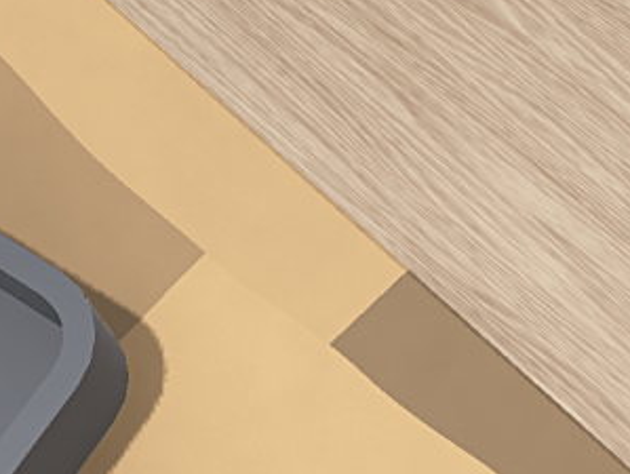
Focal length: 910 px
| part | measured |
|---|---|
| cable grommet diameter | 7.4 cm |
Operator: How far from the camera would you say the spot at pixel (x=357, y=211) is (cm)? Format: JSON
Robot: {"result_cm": 101.7}
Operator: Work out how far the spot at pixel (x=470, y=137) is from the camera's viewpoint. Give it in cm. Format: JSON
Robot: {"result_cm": 105.2}
